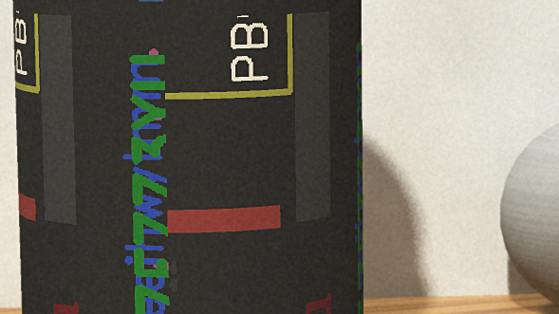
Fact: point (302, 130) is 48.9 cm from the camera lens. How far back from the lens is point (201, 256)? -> Approx. 48.3 cm
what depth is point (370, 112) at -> Approx. 66.7 cm
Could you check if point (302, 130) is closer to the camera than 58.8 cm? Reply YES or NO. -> YES
